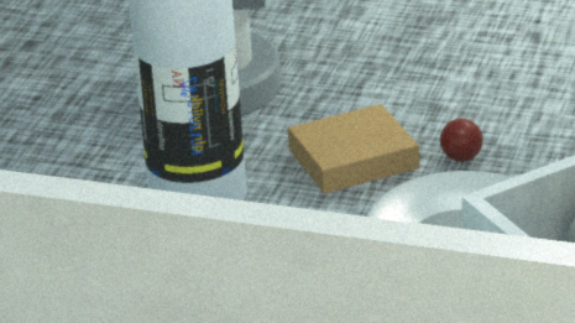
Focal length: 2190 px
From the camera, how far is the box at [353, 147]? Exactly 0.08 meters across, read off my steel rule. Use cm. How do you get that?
Real span = 8.0 cm (given)
Endpoints: (299, 162), (407, 133)
Apparent span = √((407 − 299)² + (162 − 133)²) = 112 px
Depth = focal length × real span / apparent span = 2190 × 8.0 / 112 = 156.4 cm
